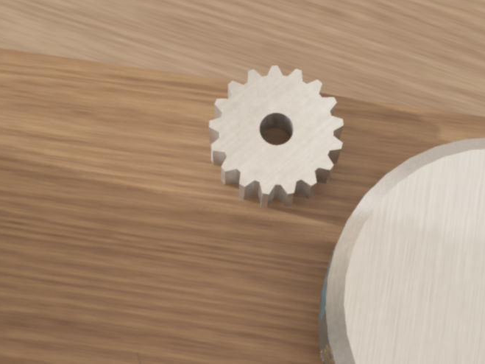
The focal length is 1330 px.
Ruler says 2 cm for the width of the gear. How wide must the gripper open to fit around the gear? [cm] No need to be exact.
2 cm
